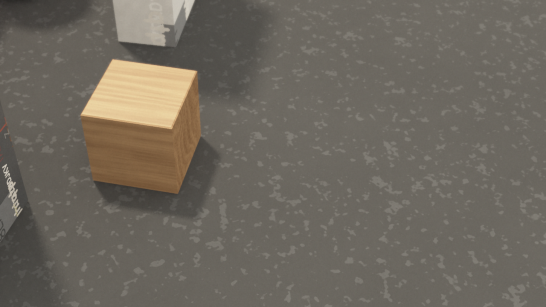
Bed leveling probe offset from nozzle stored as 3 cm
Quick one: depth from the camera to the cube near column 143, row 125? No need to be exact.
Around 38 cm.
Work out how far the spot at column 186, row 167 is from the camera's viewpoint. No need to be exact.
Roughly 42 cm from the viewpoint.
